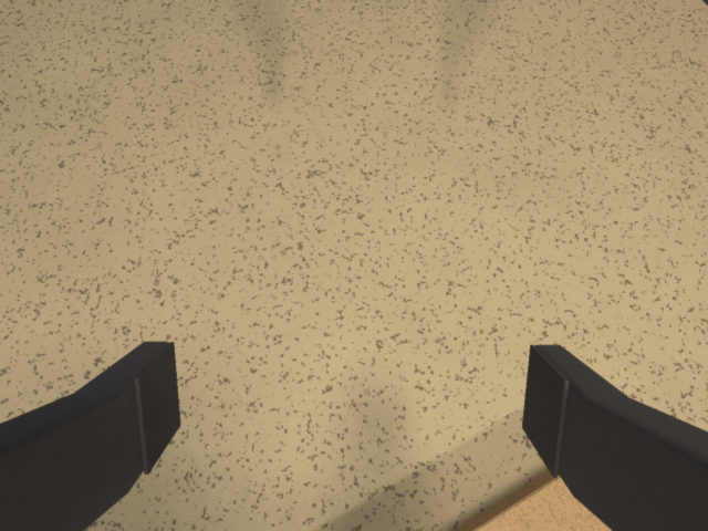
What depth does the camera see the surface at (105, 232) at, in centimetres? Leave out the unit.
26.1
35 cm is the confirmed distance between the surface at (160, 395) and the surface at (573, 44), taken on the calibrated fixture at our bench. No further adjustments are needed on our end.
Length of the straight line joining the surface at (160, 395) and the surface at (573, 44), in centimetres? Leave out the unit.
35
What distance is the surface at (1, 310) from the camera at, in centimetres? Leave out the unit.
23.6
